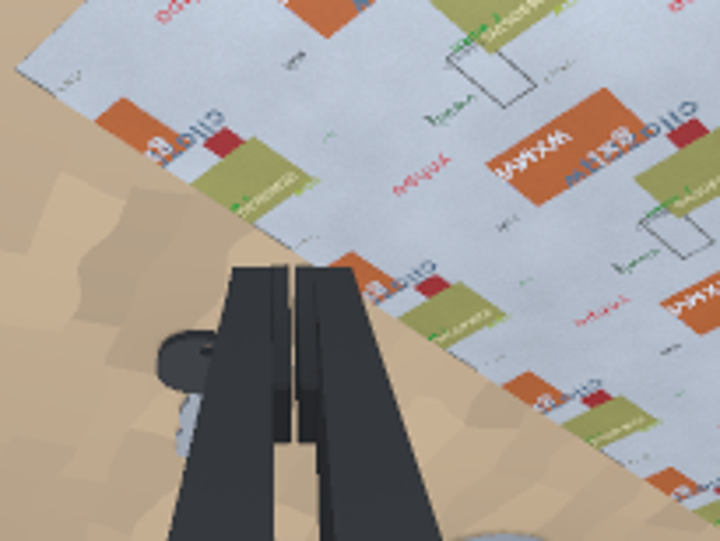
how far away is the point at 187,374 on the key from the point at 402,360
about 5.4 cm
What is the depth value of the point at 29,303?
about 26.2 cm
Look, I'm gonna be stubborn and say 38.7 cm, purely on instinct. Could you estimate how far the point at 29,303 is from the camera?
about 26.2 cm
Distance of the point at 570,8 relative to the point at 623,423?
about 14.3 cm
